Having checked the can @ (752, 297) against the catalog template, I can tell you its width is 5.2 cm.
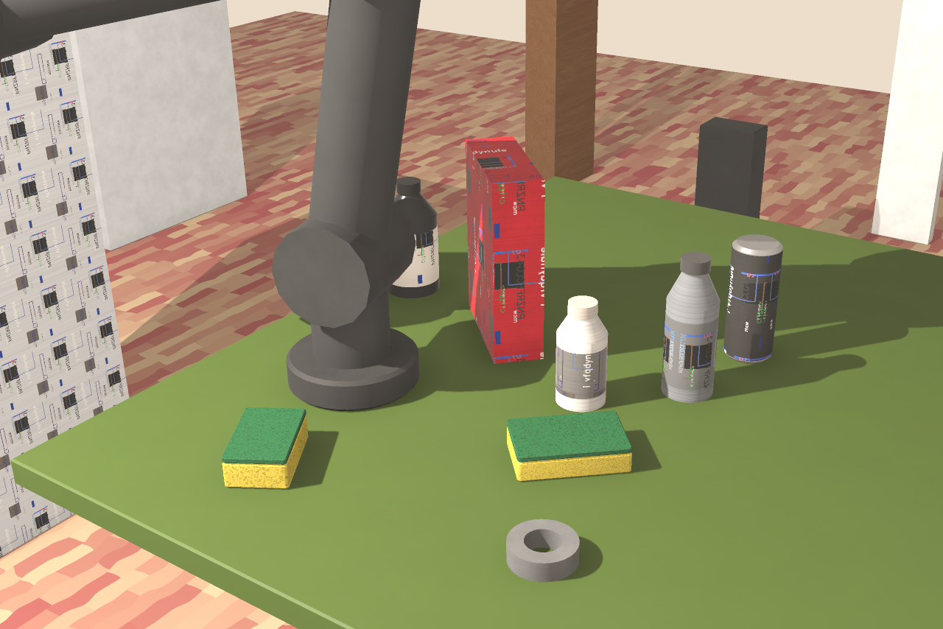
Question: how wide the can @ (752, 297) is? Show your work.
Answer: Real size = 5.2 cm (from the question)
Answer: 5.2 cm
